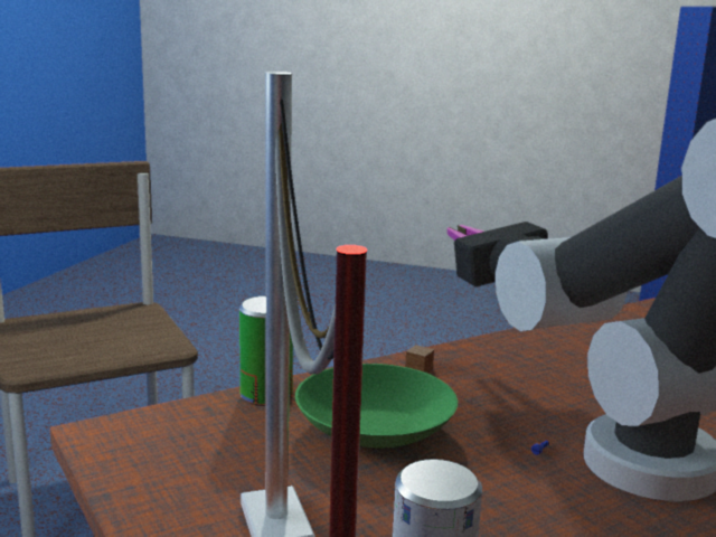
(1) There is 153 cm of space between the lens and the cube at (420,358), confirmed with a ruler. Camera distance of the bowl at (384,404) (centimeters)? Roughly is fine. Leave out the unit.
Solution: 140
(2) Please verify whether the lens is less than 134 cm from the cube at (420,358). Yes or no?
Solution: no
